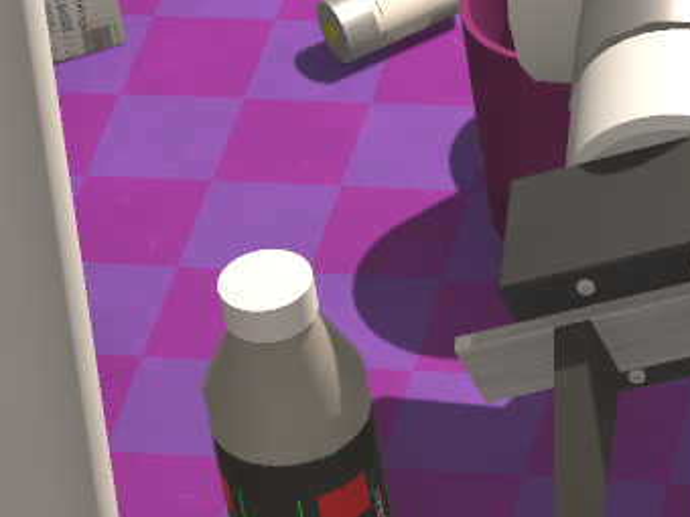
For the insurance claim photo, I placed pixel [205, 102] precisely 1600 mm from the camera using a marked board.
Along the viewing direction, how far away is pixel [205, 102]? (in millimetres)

1600

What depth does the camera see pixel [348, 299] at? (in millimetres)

1504

